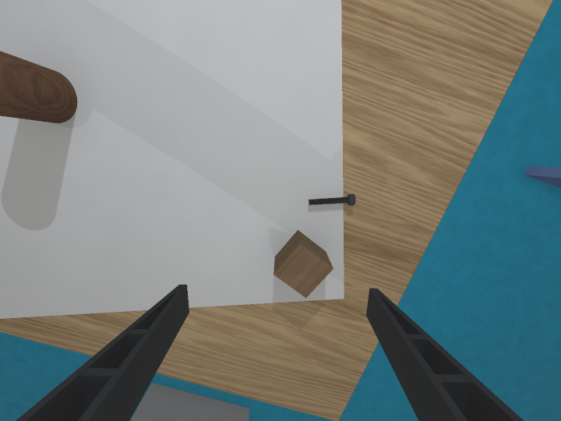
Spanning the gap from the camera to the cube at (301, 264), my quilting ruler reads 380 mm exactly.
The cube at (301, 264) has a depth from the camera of 380 mm.
